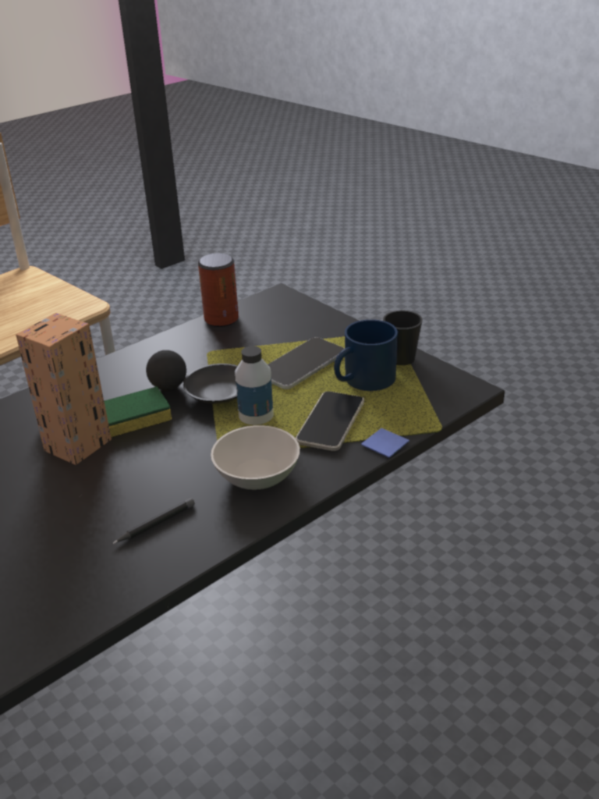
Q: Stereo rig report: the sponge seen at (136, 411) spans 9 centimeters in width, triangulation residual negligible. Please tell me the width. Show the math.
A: True size = 9.0 cm (from the question)
Answer: 9.0 cm
